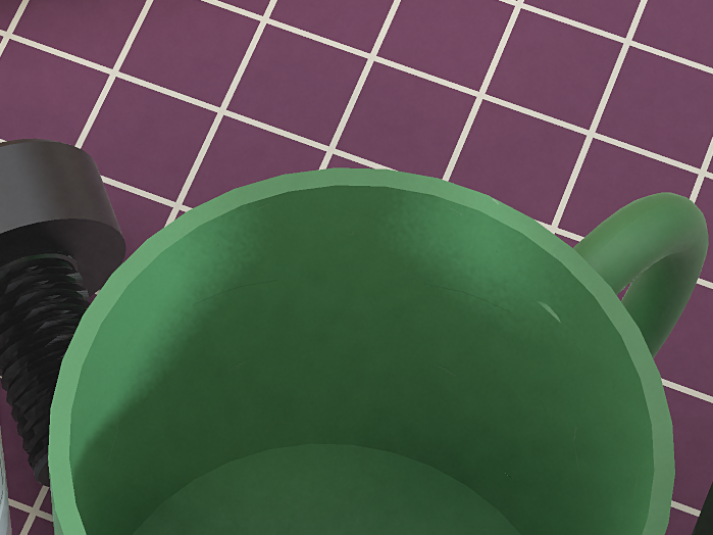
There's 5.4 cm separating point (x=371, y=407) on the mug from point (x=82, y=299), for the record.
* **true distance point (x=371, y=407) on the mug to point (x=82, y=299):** 5.4 cm
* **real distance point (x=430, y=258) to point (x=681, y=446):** 9.3 cm
